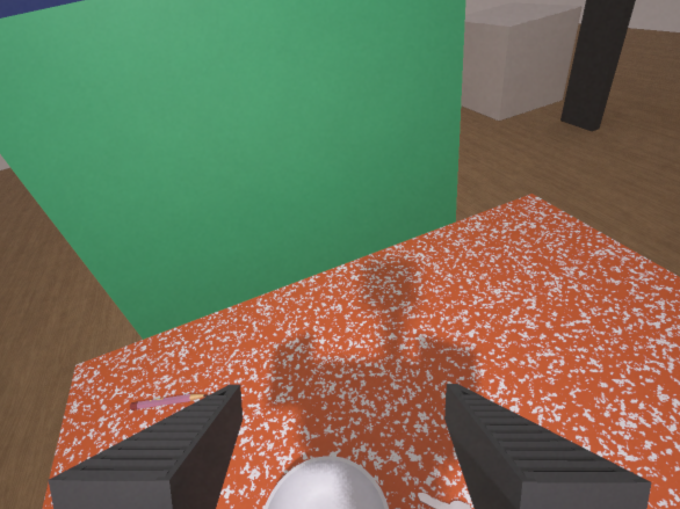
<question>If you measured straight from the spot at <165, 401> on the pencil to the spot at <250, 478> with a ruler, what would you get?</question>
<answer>Roughly 134 mm in a straight line.</answer>
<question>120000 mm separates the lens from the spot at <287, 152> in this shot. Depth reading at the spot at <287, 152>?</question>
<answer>120000 mm can't be right. It looks like about 642 mm.</answer>
